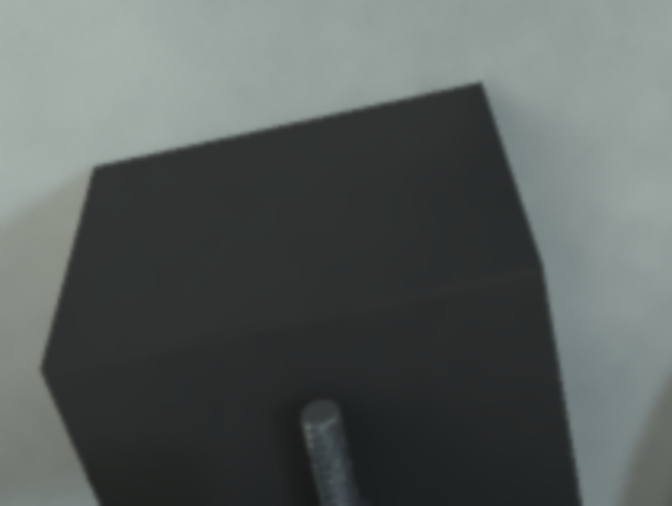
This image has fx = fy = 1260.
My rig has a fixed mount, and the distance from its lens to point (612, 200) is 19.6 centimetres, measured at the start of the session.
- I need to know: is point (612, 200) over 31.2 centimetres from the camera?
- No
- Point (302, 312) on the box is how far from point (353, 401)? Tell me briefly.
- Straight line: 1.4 centimetres.
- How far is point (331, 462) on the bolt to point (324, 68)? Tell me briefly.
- 6.2 centimetres
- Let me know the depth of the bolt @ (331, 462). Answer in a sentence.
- That's 14.7 centimetres.
